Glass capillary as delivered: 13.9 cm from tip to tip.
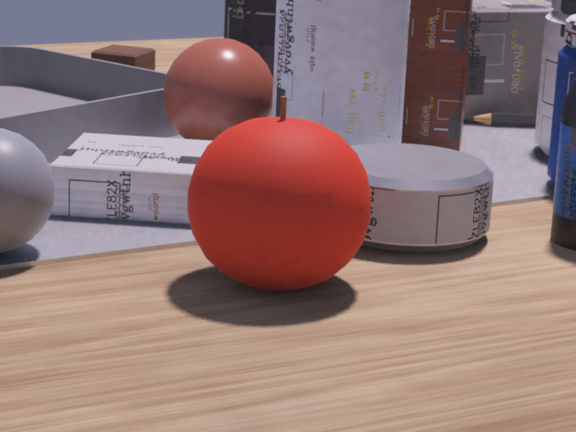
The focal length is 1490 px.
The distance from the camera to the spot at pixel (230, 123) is 85.7 cm.
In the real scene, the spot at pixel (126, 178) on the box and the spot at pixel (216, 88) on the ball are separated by 13.7 cm, point to point.
